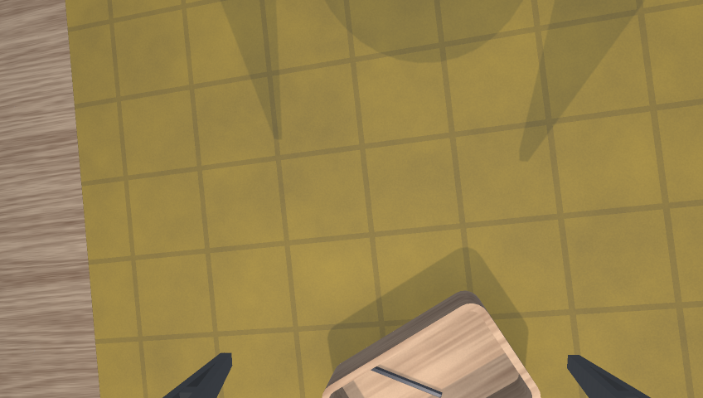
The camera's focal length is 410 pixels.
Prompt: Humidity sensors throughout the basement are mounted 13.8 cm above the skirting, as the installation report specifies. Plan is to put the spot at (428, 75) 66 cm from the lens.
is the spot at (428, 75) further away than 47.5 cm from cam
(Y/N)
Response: N

